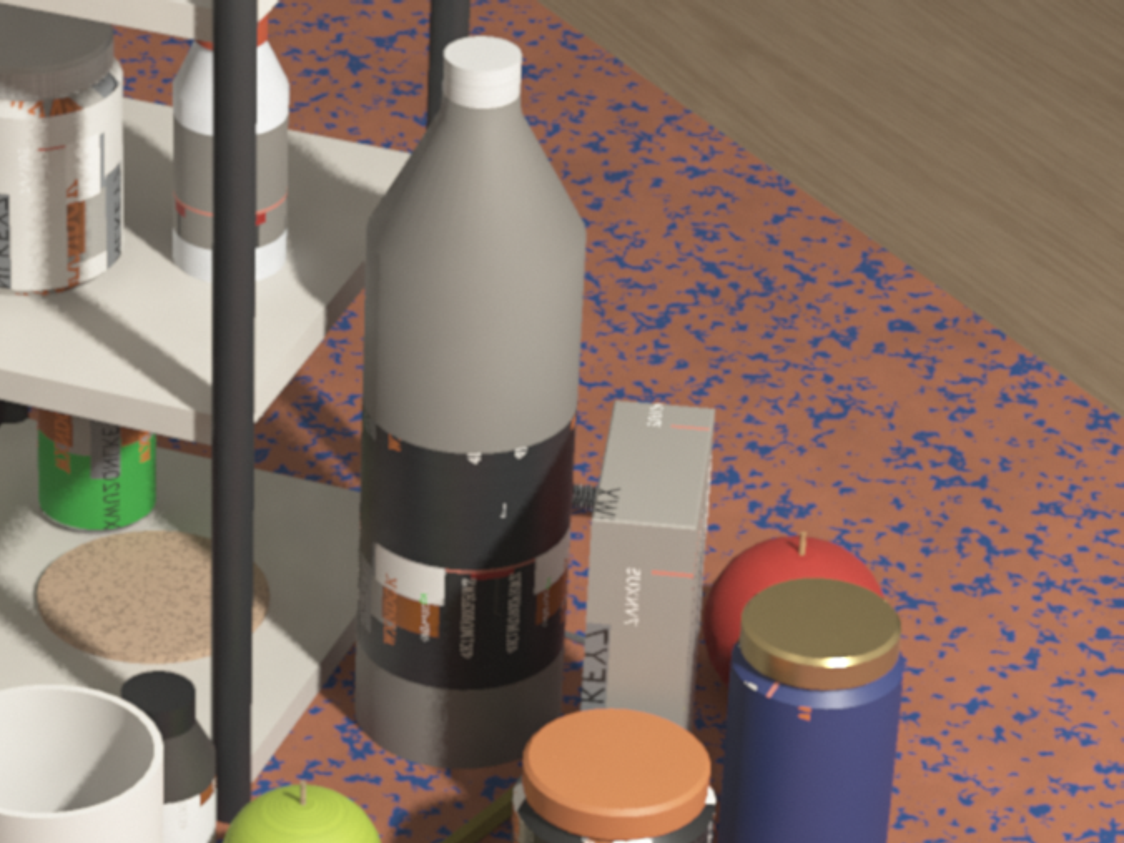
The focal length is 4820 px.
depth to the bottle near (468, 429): 193 cm
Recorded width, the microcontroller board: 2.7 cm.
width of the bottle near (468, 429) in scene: 9 cm
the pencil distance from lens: 197 cm
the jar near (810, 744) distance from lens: 189 cm
